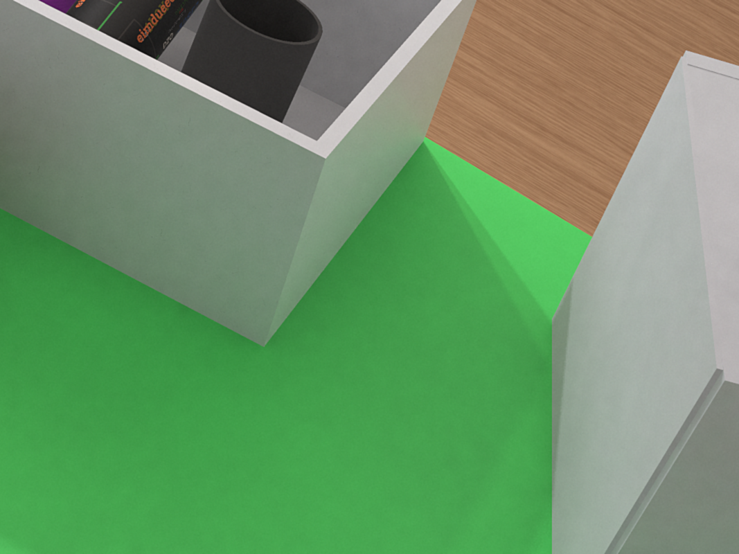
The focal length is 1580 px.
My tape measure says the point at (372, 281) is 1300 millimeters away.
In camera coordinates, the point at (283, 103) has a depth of 1255 millimeters.
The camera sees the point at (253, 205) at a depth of 1137 millimeters.
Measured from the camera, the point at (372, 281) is 1300 millimeters away.
